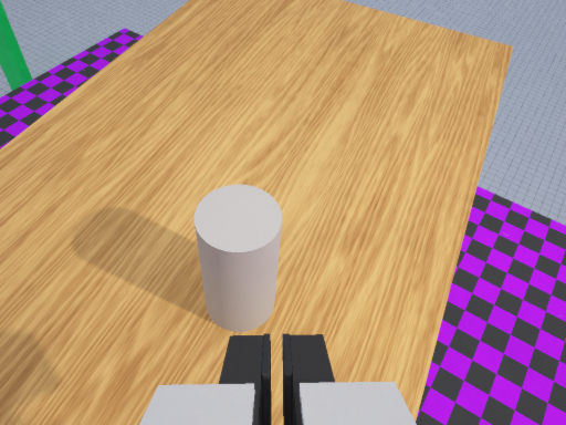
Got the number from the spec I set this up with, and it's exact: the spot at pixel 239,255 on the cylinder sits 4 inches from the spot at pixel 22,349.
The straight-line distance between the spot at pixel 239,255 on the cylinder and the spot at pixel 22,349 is 4 inches.
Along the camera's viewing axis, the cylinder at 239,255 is 6 inches out.
